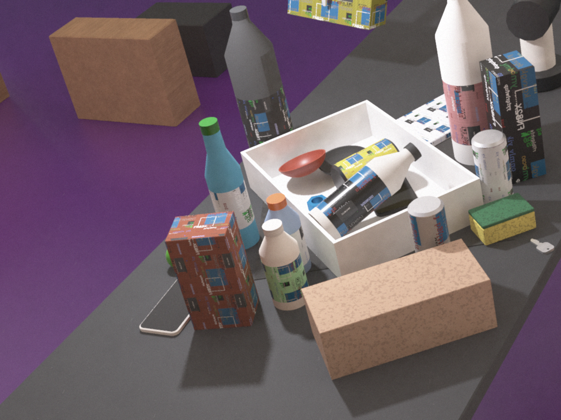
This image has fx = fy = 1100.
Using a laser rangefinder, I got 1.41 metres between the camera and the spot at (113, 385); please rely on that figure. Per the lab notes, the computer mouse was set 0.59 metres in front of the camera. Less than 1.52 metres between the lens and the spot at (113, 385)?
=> Yes.
